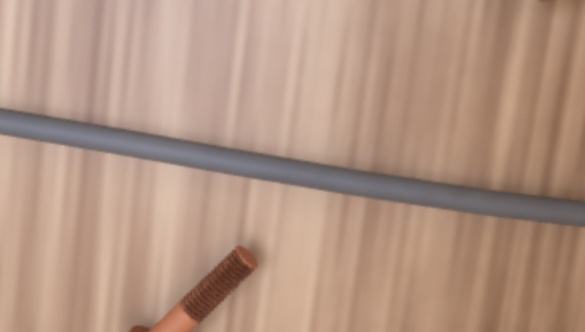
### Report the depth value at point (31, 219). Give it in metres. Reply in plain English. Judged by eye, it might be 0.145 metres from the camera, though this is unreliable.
About 0.166 metres.

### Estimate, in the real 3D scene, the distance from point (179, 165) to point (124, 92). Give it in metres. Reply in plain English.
It comes to 0.018 metres.

